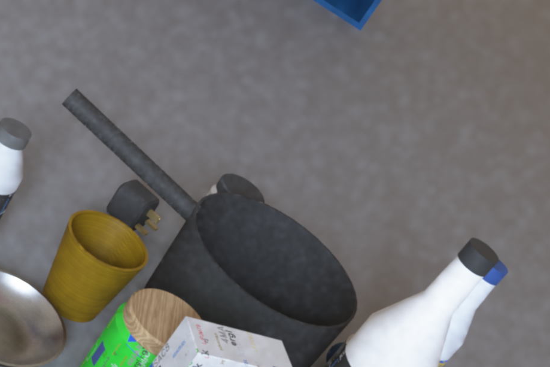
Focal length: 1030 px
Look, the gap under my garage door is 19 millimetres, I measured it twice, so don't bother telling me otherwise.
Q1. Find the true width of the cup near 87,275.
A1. Around 73 millimetres across.

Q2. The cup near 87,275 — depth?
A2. I'd estimate 951 millimetres.

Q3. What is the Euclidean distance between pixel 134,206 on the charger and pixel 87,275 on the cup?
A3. 210 millimetres or so.

